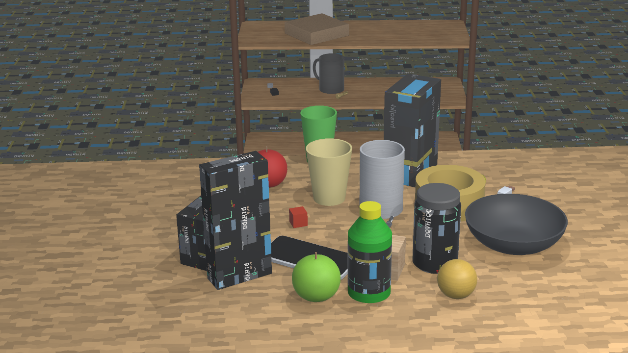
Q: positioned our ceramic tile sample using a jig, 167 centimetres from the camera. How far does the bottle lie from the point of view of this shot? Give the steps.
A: Real span: about 14.8 cm
Endpoints: (369, 201), (369, 302)
Apparent span = 302 - 201 = 101 px
Focal length: about 990 px
Distance from the camera = focal length * real span / apparent span = 990 * 14.8 / 101 = 145.1 cm
